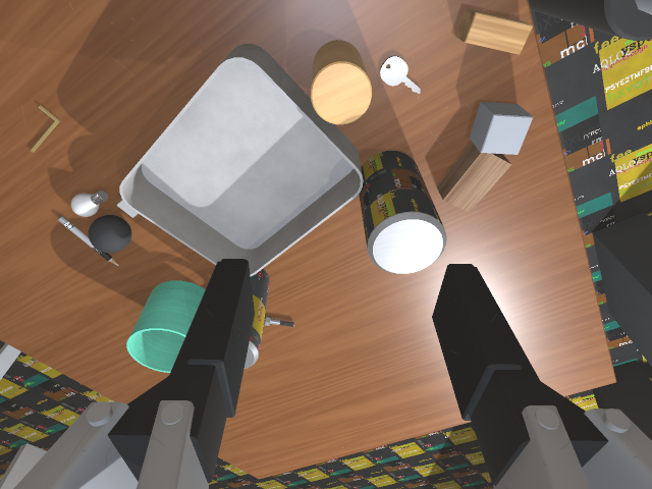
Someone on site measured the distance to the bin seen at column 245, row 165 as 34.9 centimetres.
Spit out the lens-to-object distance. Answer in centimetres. 34.9 centimetres.
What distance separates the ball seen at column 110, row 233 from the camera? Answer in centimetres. It's 36 centimetres away.
